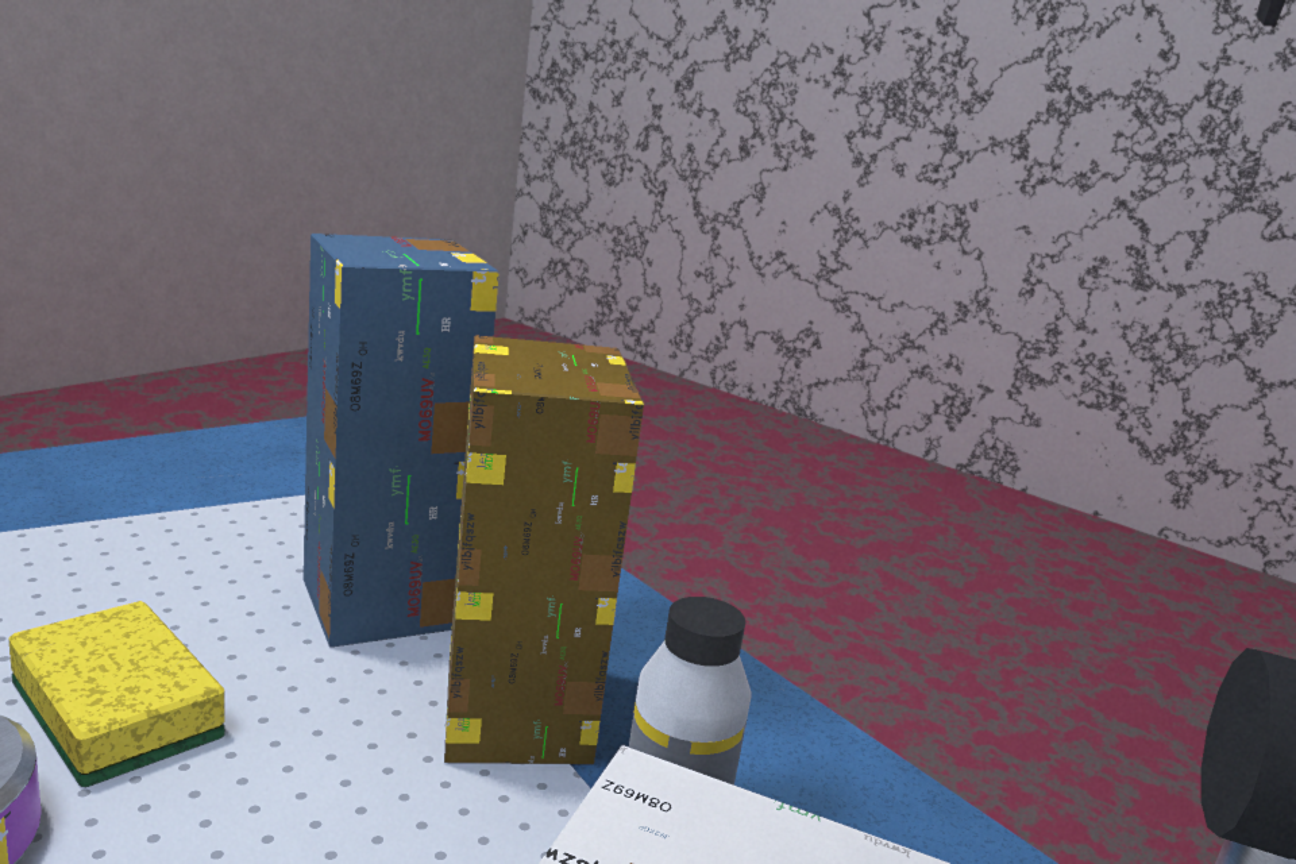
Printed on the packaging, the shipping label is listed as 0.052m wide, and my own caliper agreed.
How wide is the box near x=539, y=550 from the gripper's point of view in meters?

0.068

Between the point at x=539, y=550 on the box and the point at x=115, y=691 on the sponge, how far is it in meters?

0.187

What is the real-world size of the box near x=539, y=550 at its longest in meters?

0.188

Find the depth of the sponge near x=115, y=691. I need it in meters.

0.427

